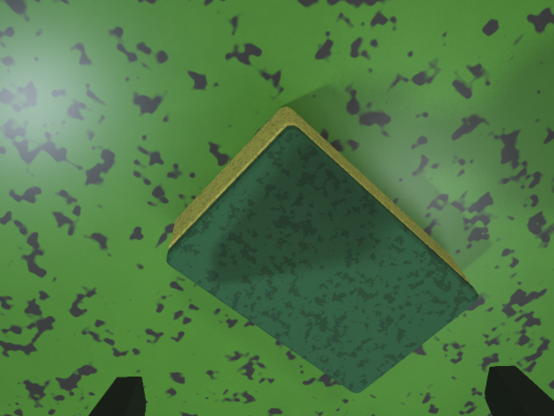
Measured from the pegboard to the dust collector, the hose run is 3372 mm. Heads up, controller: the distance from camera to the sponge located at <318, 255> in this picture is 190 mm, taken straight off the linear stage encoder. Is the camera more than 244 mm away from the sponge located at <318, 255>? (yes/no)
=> No.
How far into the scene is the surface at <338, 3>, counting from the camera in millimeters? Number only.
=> 182
